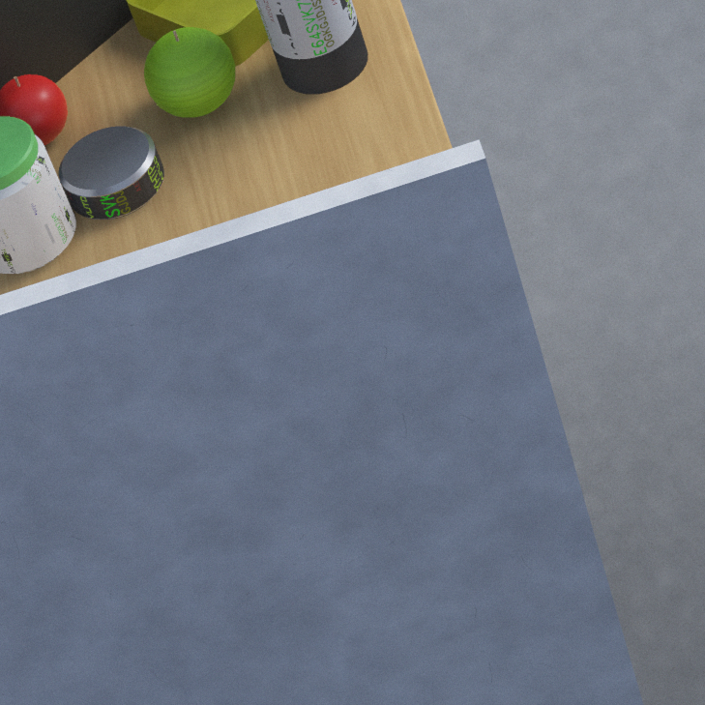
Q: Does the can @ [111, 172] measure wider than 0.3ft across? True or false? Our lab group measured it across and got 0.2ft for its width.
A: False
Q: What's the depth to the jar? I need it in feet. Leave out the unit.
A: 5.3
